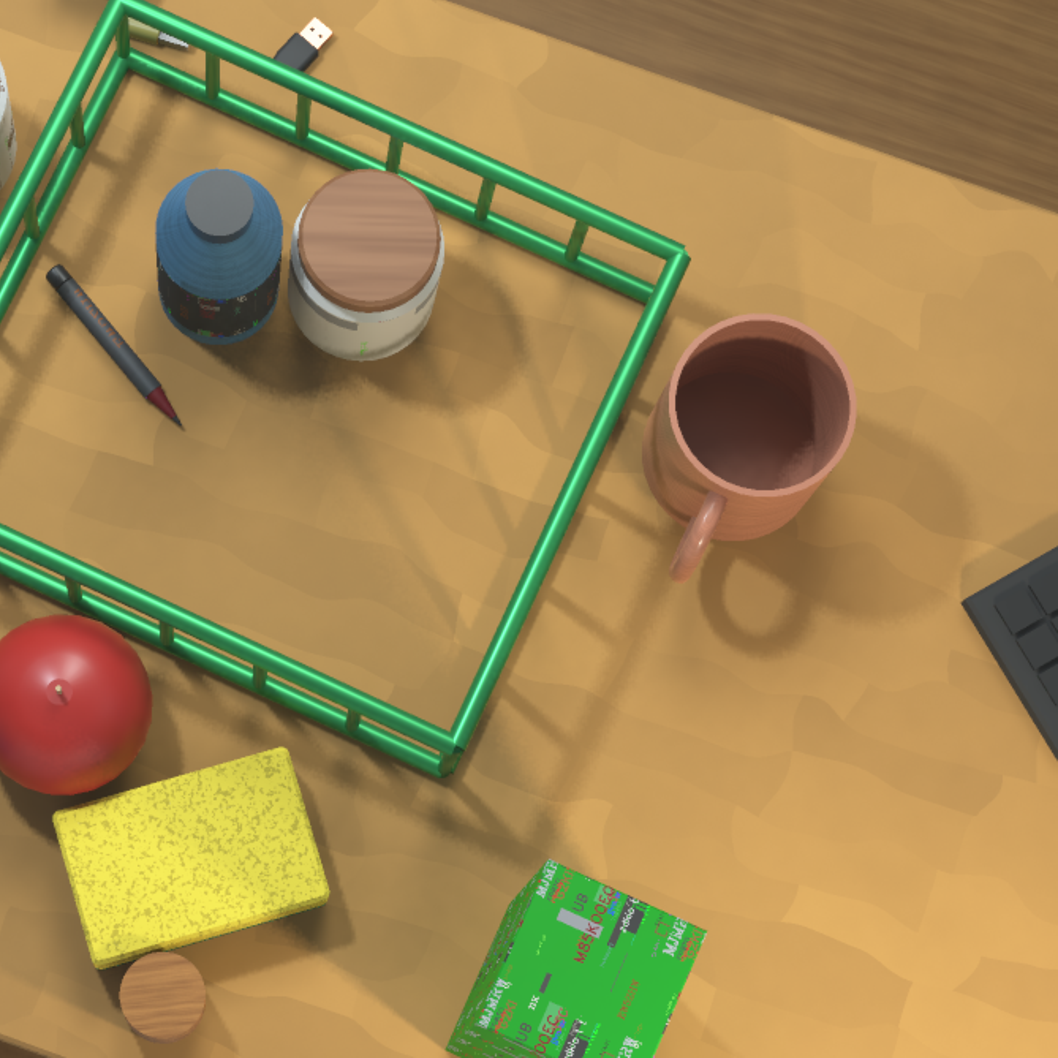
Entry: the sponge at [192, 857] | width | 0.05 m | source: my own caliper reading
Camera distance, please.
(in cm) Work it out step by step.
Actual size ~ 5.0 cm (as stated)
Edge pixels: (169, 780), (214, 937)
Size in pixels = sqrt((214 - 169)**2 + (937 - 780)**2) = 163 px
Focal length ~ 3570 px
Depth = focal length * actual size / size in pixels = 3570 * 5.0 / 163 = 109.5 cm
